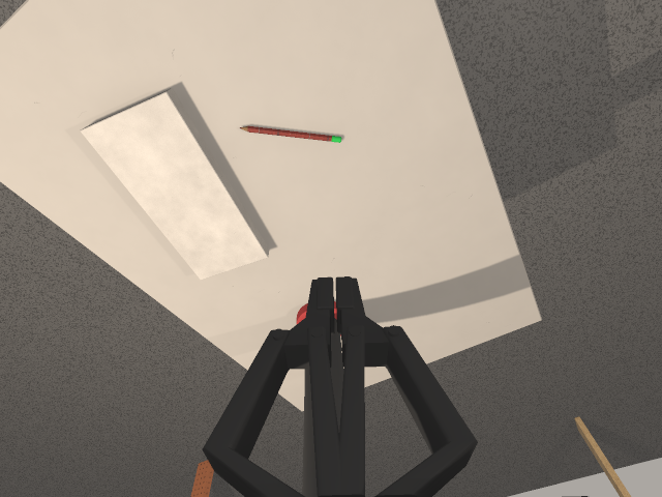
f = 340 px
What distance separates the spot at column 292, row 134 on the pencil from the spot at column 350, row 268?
9 inches or so.
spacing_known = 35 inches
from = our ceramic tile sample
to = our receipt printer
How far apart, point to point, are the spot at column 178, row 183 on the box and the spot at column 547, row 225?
64.4 inches or so.
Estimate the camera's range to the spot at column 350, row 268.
21.4 inches.
